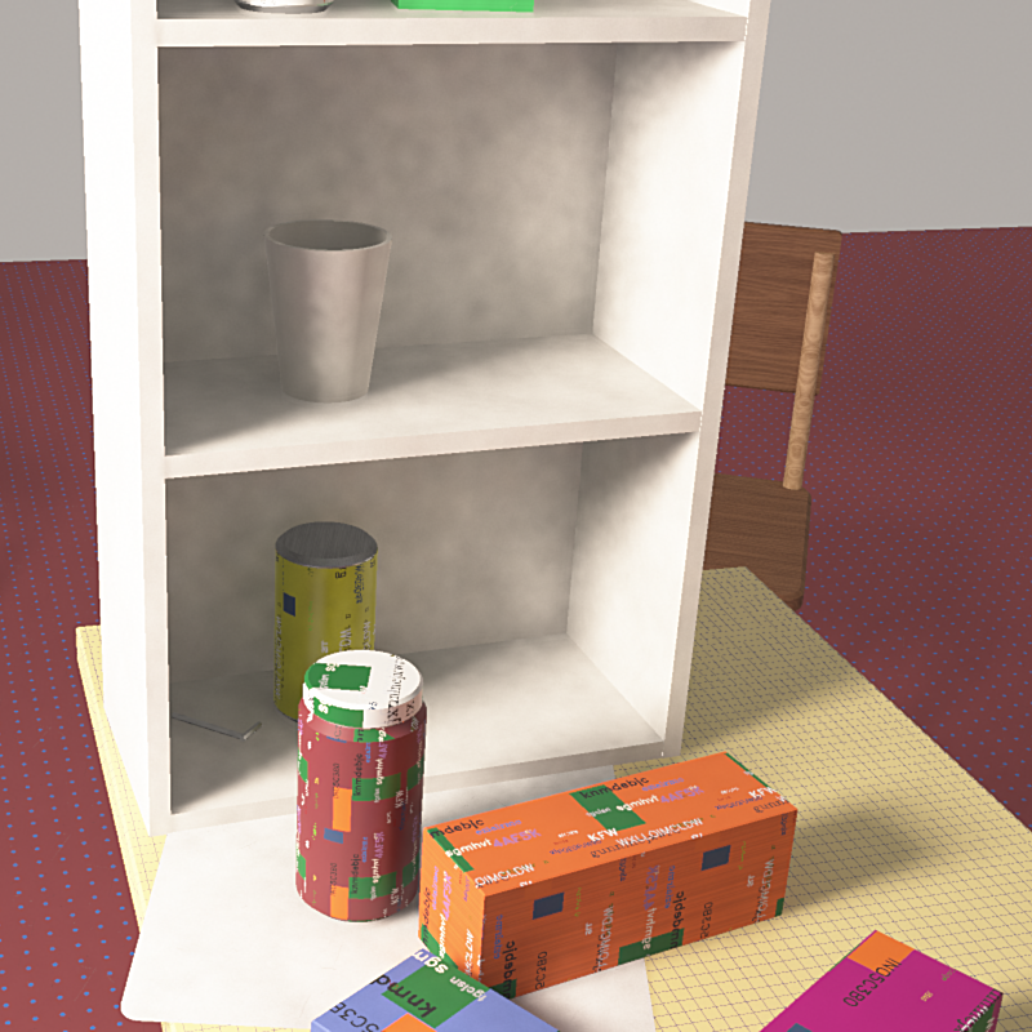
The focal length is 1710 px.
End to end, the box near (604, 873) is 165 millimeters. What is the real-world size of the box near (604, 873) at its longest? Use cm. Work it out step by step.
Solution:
Real size ≈ 16.5 cm (given)
So the length is 16.5 cm.
